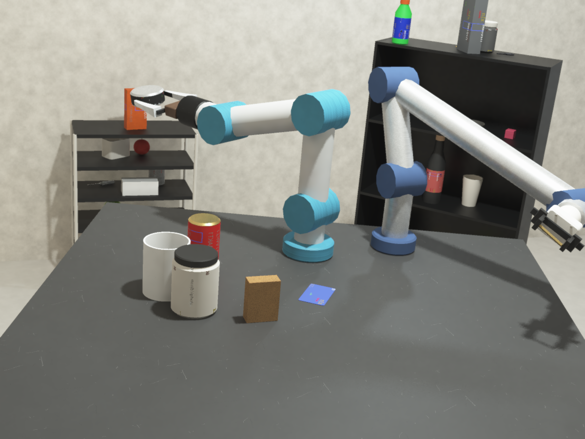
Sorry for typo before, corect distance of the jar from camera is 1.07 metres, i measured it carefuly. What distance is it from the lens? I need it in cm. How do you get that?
Distance from the camera ~ 107.0 cm (from the question)
There's nothing to calculate: the depth is 107.0 cm.
